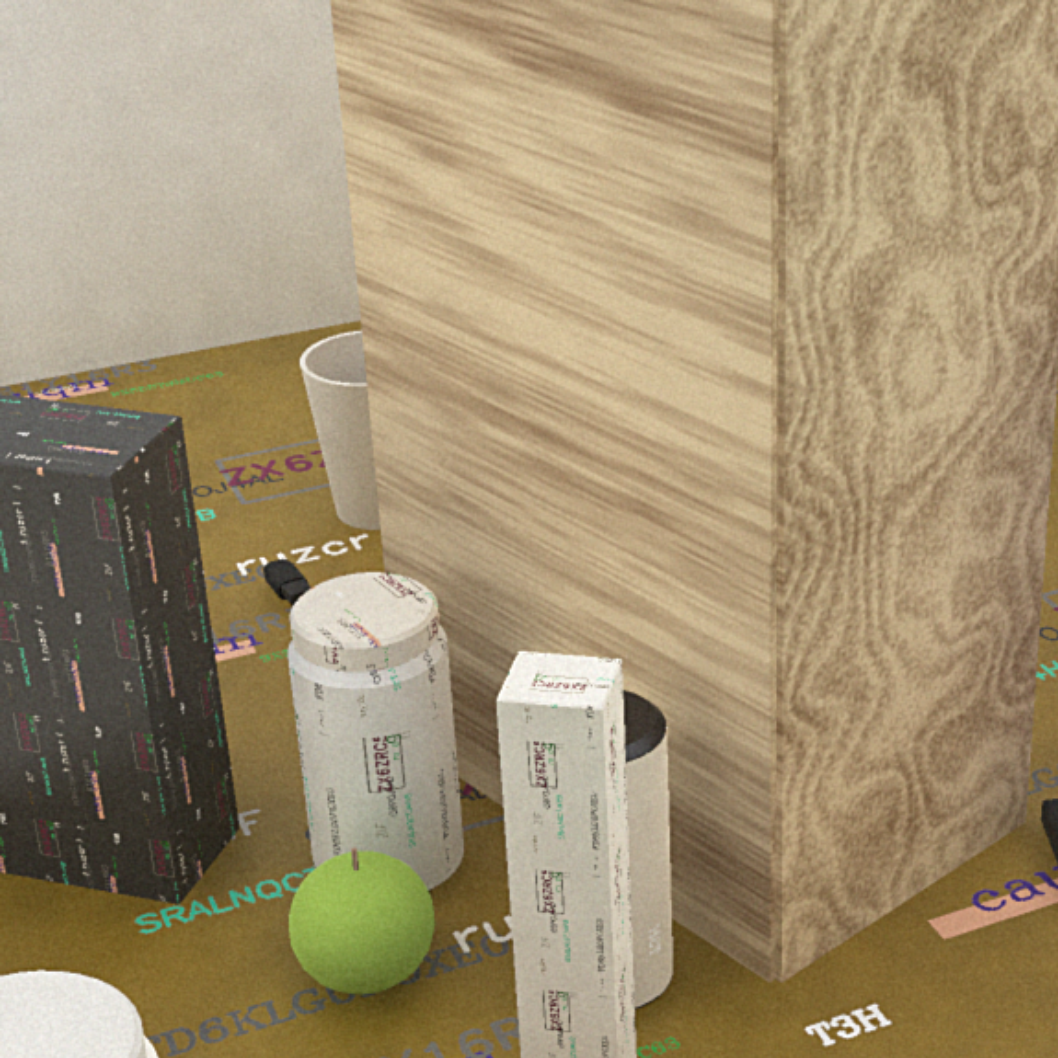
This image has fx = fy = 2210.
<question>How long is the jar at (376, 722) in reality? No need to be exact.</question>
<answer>roughly 12 centimeters</answer>
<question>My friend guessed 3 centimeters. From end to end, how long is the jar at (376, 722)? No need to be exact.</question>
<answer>roughly 12 centimeters</answer>
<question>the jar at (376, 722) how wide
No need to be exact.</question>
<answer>roughly 7 centimeters</answer>
